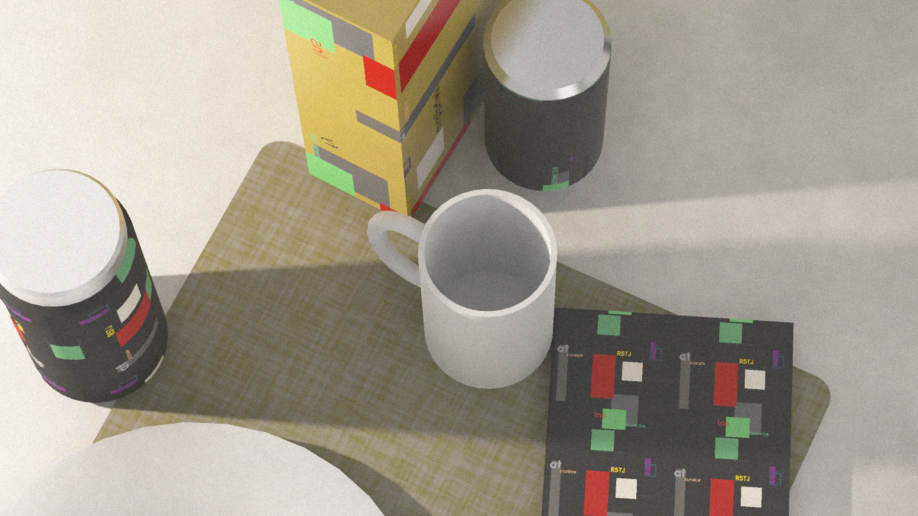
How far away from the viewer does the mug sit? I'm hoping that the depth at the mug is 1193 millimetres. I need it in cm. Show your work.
True size ≈ 7.9 cm
Endpoints: (423, 310), (554, 239)
Size in pixels = √((554 - 423)² + (310 - 239)²) = 149 px
Focal length ≈ 2440 px
Depth = focal length × true size / size in pixels = 2440 × 7.9 / 149 = 129.4 cm
